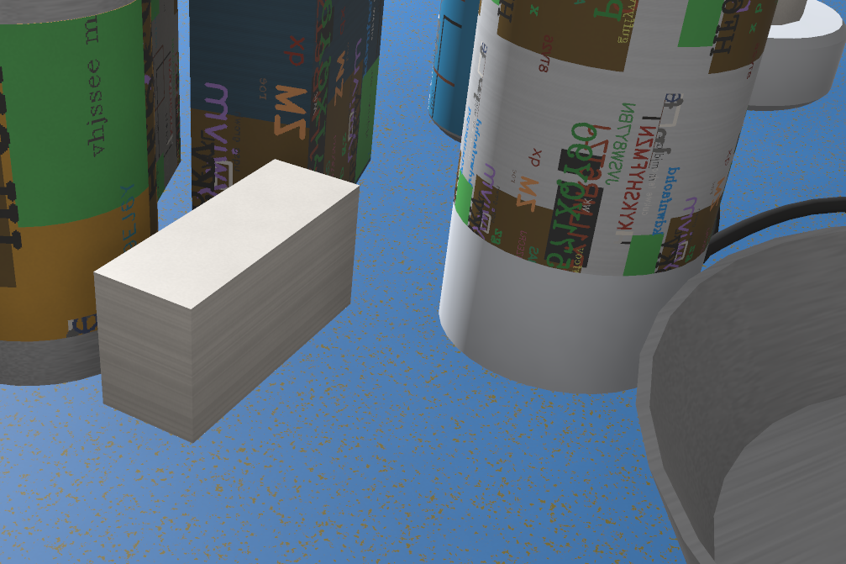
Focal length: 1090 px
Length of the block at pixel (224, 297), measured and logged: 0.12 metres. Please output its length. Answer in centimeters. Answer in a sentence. No need to estimate: it's 12 cm.
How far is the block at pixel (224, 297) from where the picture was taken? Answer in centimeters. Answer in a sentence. The depth is 34.9 cm.
